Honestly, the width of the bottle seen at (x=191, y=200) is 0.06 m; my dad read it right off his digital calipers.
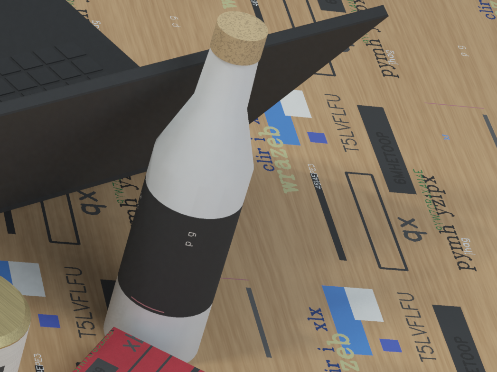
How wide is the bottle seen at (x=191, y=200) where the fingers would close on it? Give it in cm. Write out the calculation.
Actual size = 6.0 cm, as given
No estimate is needed, so the answer is 6.0 cm.
